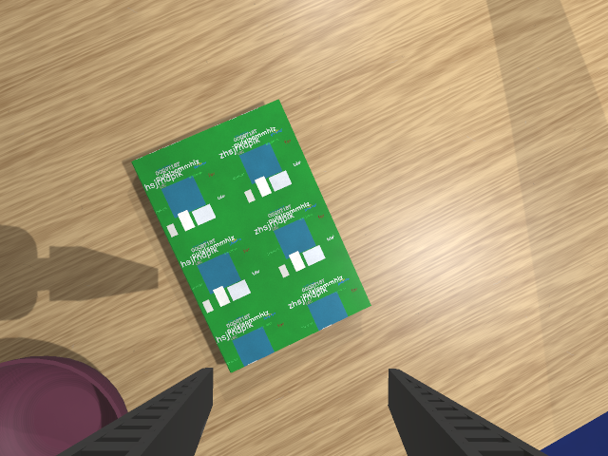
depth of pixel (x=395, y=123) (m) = 0.34
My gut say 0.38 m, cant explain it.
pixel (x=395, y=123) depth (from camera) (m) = 0.34
